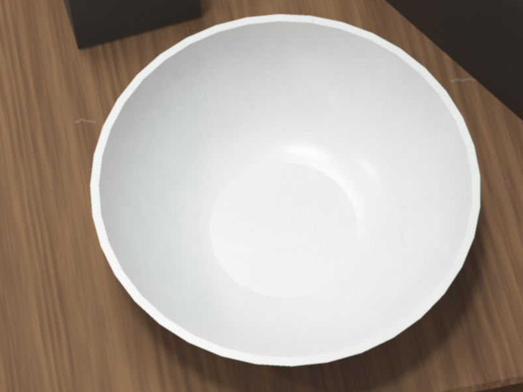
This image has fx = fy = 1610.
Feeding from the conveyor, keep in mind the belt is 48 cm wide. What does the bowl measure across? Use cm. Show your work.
Distance from the camera ≈ 58.7 cm
Opposite edges: (90, 190), (479, 190)
Apparent span = 479 − 90 = 389 px
True span = distance from the camera × apparent span ÷ focal length = 58.7 × 389 ÷ 1610 = 14.2 cm
